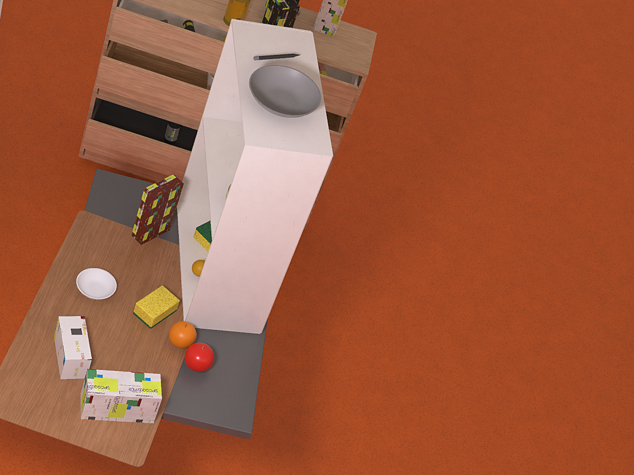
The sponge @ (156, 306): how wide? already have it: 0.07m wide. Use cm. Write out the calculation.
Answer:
Physical size ≈ 7.0 cm, as given
No estimate is needed, so the answer is 7.0 cm.
